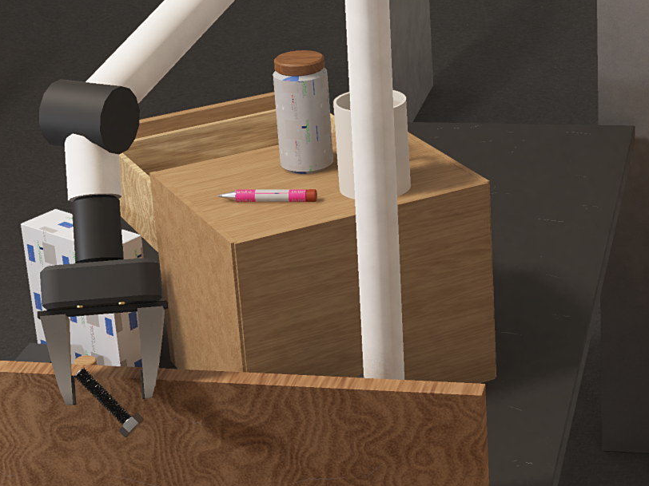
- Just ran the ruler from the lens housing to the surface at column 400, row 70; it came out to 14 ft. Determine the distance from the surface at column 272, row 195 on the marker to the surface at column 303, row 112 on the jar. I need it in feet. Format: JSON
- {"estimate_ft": 0.3}
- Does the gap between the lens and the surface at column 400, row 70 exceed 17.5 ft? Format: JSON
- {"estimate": false}
